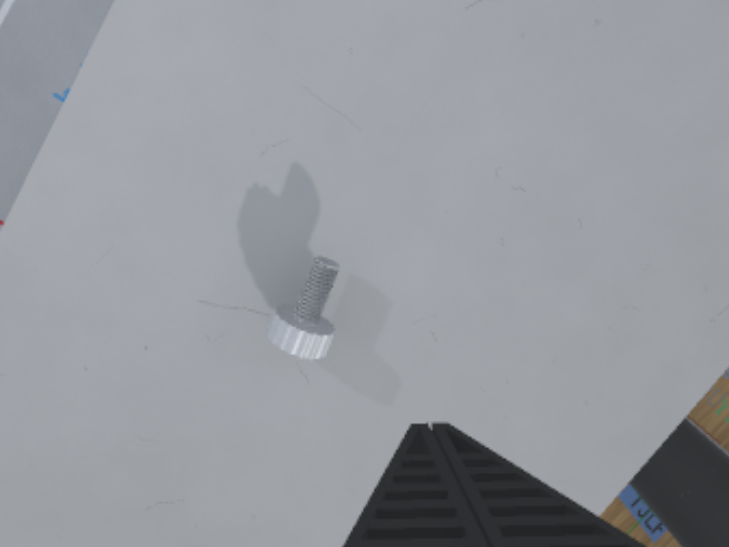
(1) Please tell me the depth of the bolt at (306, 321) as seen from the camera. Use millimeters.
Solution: About 277 millimeters from the camera.
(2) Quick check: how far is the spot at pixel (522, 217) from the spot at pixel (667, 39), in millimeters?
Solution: 92 millimeters or so.
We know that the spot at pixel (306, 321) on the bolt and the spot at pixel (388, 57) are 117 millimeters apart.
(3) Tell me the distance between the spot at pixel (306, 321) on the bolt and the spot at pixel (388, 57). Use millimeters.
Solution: I get 117 millimeters.
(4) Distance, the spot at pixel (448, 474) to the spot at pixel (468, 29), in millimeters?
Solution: I get 198 millimeters.
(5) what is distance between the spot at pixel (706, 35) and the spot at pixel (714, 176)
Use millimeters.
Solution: I get 60 millimeters.
